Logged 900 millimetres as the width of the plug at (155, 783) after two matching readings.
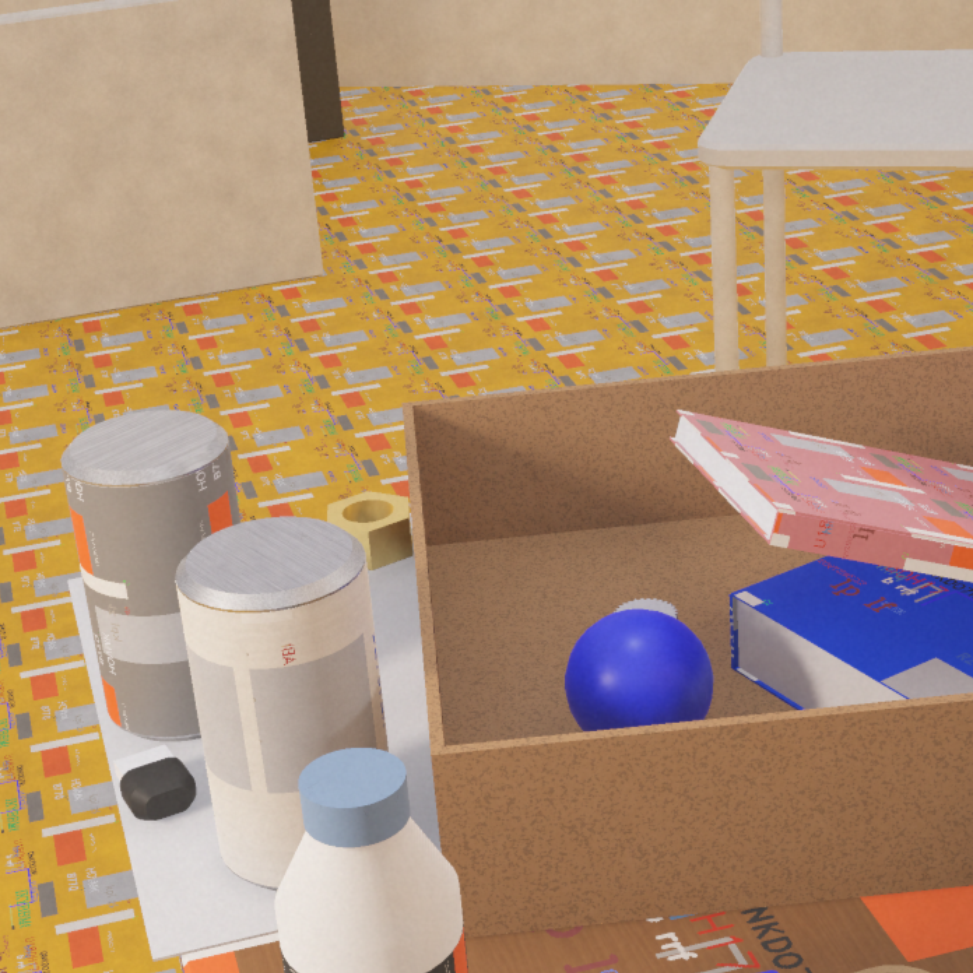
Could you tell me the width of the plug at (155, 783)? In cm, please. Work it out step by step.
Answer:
900 millimetres can't be right, so I'll go by the picture.
Distance from the camera ≈ 78.2 cm
Edge pixels: (122, 795), (189, 772)
Apparent size = √((189 − 122)² + (795 − 772)²) = 71 px
Focal length ≈ 2050 px
Physical size = distance from the camera × apparent size ÷ focal length = 78.2 × 71 ÷ 2050 = 2.7 cm
